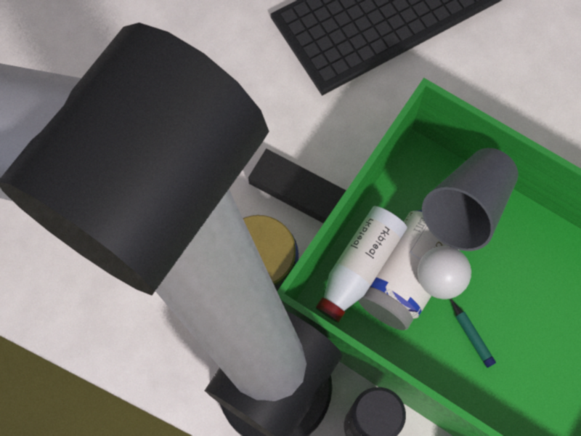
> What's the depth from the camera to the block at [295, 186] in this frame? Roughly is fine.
~1.05 m
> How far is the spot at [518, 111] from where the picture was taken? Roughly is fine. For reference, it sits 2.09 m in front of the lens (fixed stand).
2.09 m
